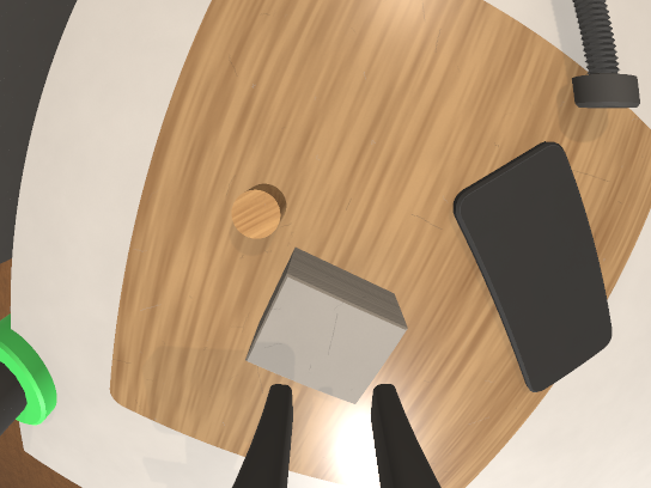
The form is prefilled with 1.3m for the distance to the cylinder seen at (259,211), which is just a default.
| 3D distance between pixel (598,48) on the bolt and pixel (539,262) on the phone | 0.121m |
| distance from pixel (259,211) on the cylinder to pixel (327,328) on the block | 0.059m |
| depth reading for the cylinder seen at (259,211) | 0.158m |
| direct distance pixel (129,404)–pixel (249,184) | 0.183m |
